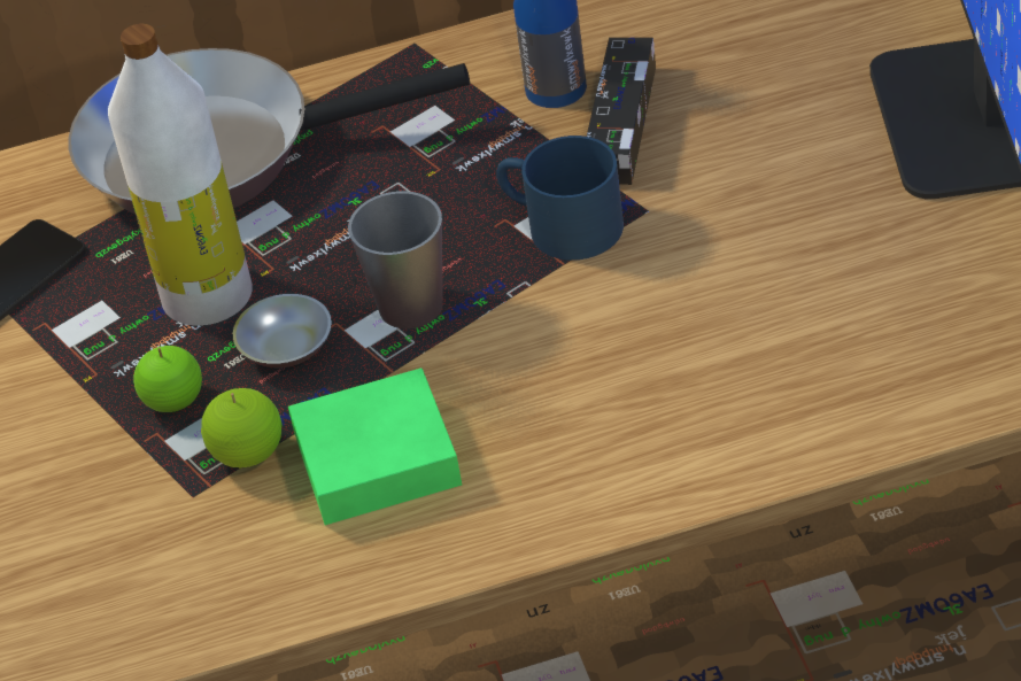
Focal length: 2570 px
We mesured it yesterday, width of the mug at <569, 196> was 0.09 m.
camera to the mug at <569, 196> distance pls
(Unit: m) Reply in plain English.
The depth is 2.3 m.
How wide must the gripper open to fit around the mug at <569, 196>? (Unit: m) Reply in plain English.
0.09 m wide.
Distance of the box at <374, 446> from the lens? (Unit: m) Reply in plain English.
Depth: 2.16 m.
